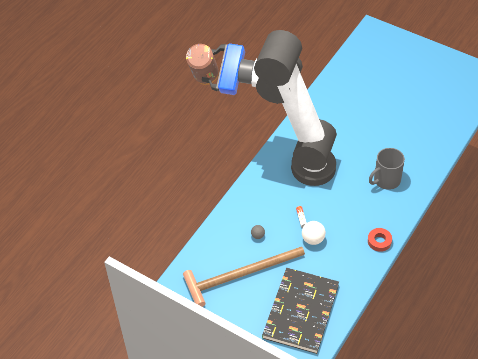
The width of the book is 0.15 m.
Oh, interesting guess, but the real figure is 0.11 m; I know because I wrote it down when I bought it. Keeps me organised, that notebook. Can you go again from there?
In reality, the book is 0.11 m wide.
